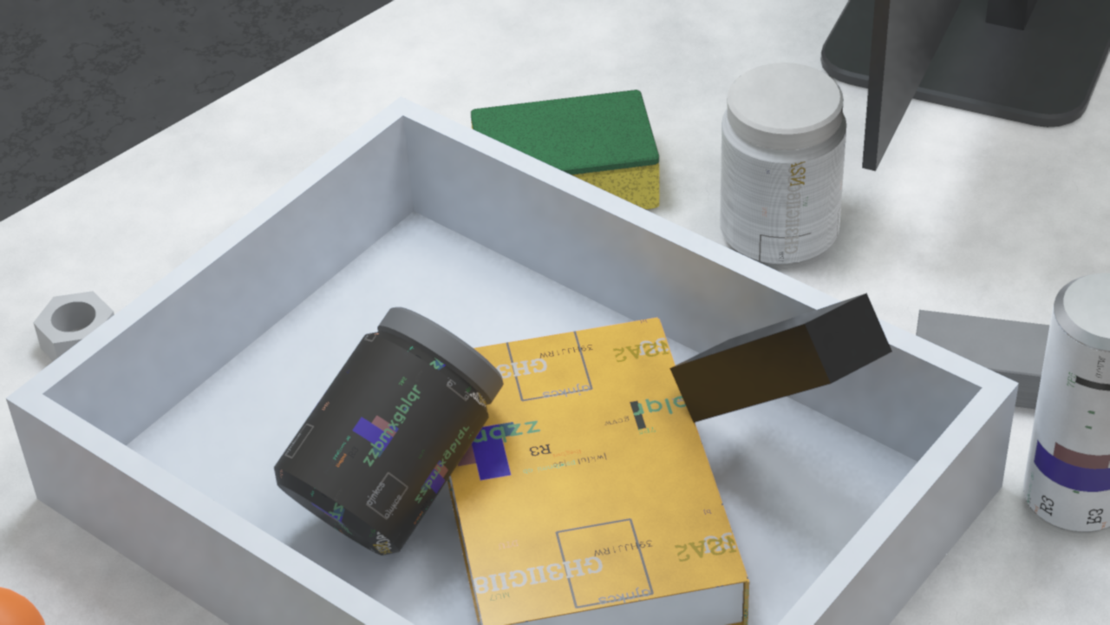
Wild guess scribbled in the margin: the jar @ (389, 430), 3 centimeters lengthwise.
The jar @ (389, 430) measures 7.3 centimeters across.
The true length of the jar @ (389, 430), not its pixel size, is 10.9 centimeters.
